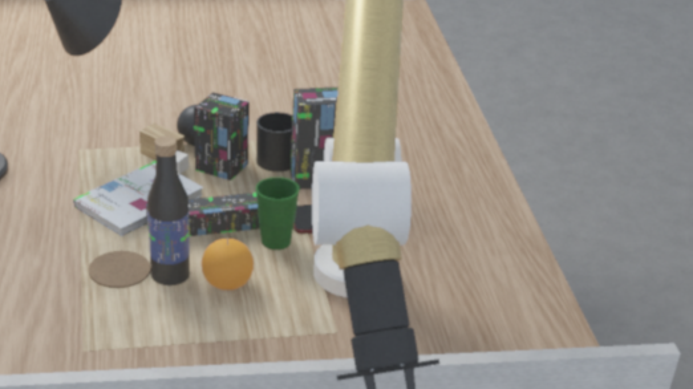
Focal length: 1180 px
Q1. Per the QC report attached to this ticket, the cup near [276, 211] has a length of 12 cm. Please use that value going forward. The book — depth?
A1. 204 cm

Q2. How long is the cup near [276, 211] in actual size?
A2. 12 cm

